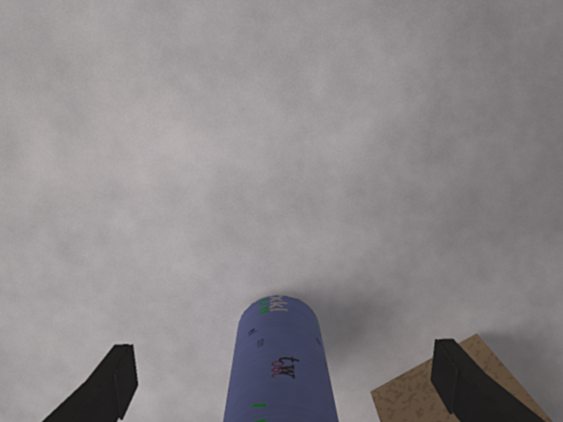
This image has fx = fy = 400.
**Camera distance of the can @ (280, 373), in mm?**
about 178 millimetres

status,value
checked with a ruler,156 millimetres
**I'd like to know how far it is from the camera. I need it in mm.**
156 millimetres

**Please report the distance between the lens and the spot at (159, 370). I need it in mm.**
about 235 millimetres

